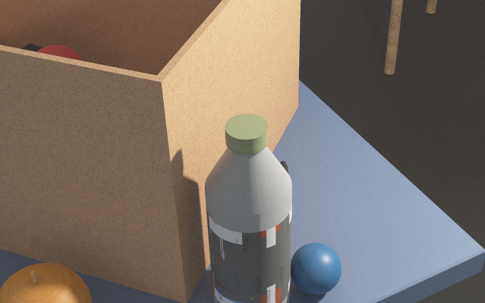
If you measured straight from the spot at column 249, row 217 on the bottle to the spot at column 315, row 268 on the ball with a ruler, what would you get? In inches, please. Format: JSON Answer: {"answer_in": 4}
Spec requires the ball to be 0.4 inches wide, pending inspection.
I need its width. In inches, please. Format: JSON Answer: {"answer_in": 1.6}
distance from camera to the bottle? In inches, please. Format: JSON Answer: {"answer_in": 20.3}
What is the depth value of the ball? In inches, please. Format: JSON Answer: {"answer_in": 23.1}
